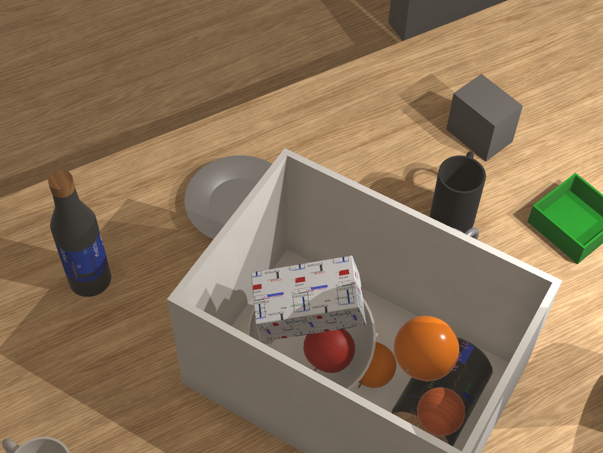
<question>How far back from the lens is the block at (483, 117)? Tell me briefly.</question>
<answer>About 152.3 cm.</answer>
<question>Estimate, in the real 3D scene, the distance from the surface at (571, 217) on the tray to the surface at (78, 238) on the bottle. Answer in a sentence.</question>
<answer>It's about 71.4 cm.</answer>
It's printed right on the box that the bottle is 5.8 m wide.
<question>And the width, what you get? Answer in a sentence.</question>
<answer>That 5.8 m doesn't fit this picture. I'd estimate 5.8 cm.</answer>
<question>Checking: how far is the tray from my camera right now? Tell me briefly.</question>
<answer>Roughly 152.1 cm from the viewpoint.</answer>
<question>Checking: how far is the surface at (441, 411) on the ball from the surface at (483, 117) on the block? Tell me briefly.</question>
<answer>Approximately 51 cm.</answer>
